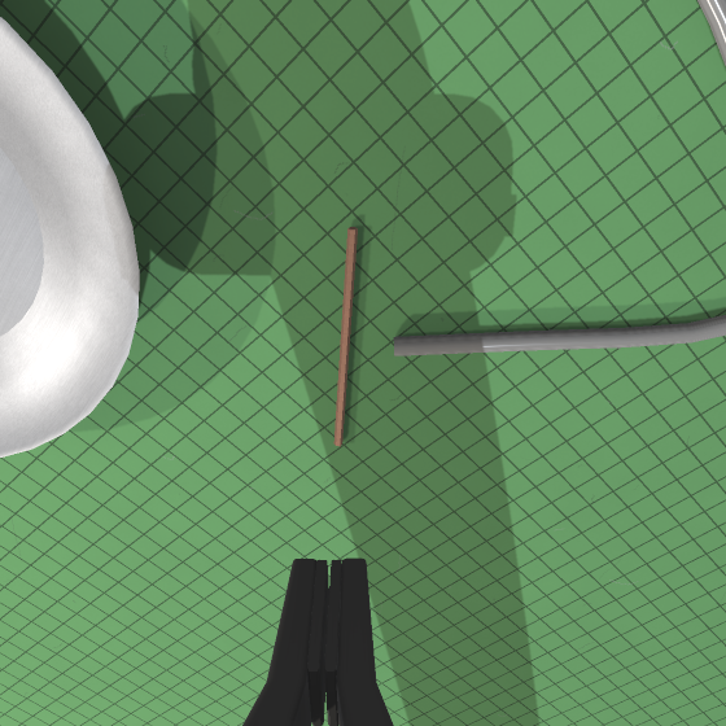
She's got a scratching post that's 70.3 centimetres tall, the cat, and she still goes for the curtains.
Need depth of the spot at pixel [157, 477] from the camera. 25.6 centimetres
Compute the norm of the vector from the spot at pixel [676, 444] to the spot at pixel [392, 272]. 12.3 centimetres
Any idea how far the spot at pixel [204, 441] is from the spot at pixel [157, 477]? 2.7 centimetres
